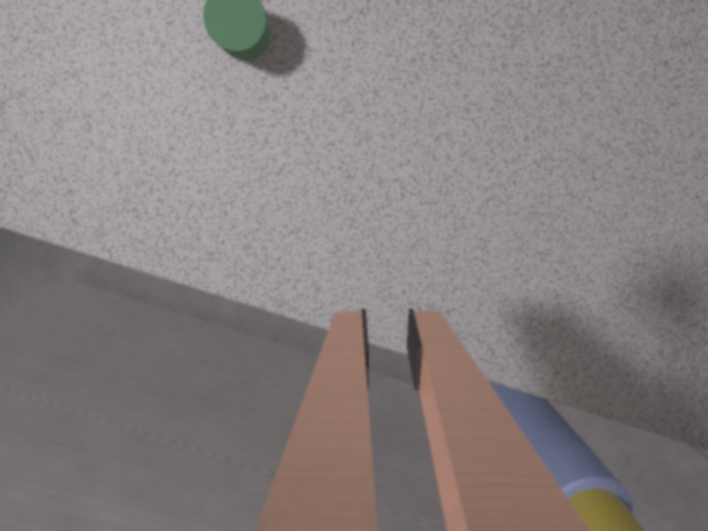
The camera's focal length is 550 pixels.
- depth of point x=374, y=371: 125.5 centimeters
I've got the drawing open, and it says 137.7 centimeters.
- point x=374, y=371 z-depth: 137.7 centimeters
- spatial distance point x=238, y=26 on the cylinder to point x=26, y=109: 19.7 centimeters
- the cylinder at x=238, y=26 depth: 37.7 centimeters
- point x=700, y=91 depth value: 48.9 centimeters
